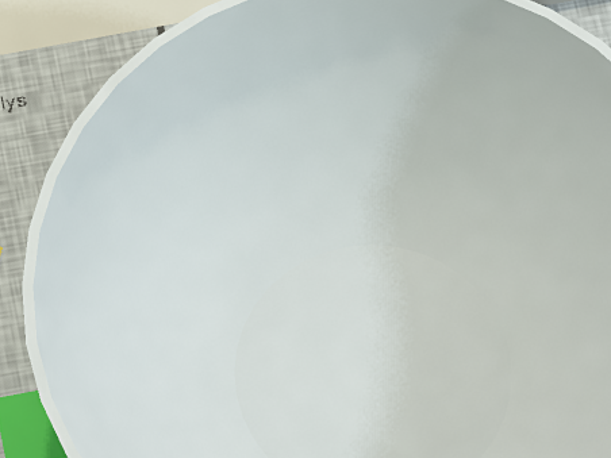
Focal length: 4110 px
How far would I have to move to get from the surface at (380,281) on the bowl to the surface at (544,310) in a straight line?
48mm
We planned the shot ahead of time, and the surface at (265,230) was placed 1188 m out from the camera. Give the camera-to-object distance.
I think there's been a mix-up: it looks like 1188mm, not 1188 m.
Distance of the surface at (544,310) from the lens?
1179mm
